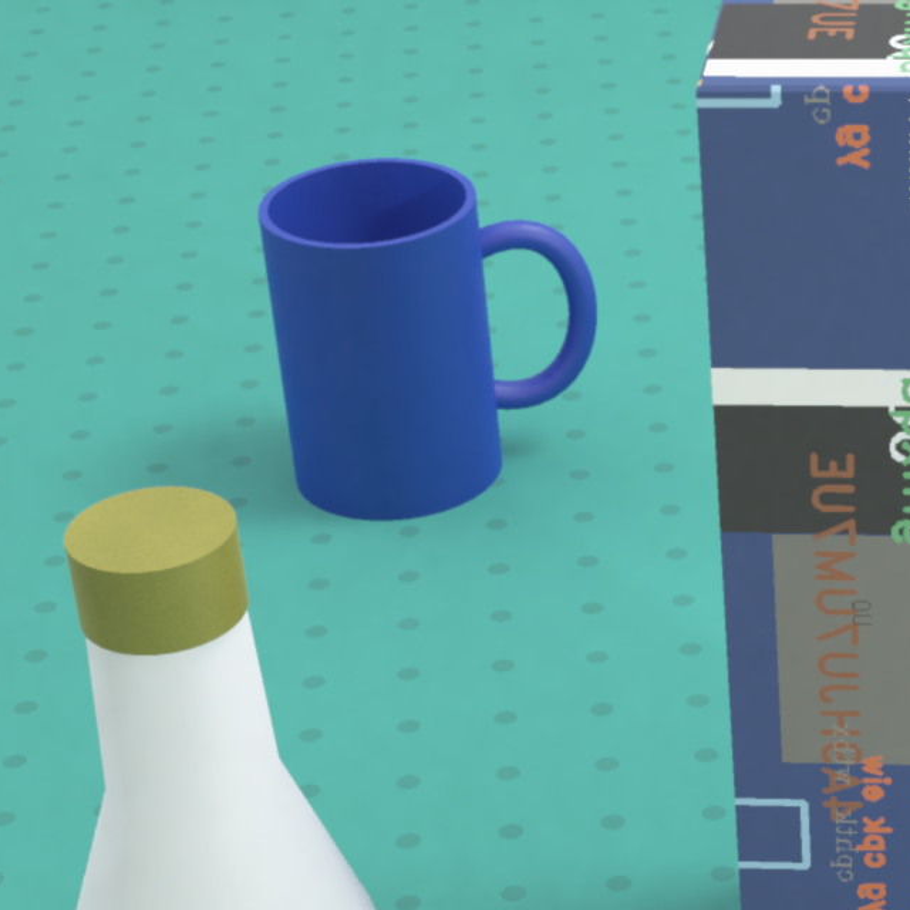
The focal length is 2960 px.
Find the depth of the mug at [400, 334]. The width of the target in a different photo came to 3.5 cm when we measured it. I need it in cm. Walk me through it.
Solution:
Actual size ≈ 10.6 cm
Endpoints: (277, 354), (596, 309)
Apparent size = √((596 − 277)² + (354 − 309)²) = 322 px
Distance = focal length × actual size / apparent size = 2960 × 10.6 / 322 = 97.4 cm
